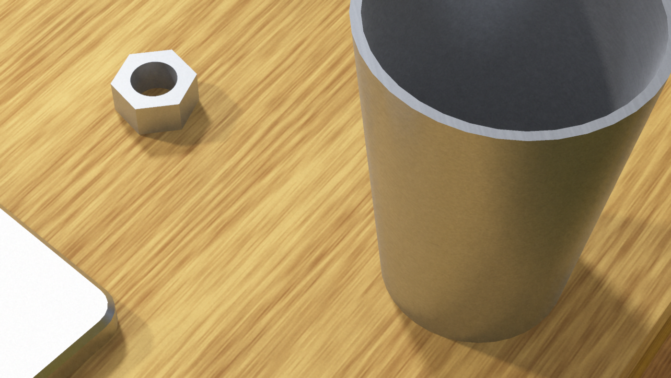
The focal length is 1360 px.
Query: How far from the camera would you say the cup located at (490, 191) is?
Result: approximately 34.4 centimetres
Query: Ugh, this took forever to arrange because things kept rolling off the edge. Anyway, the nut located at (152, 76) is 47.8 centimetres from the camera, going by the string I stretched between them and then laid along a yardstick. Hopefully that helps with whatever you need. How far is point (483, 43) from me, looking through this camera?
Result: approximately 40.7 centimetres
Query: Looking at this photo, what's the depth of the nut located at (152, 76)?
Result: 47.8 centimetres
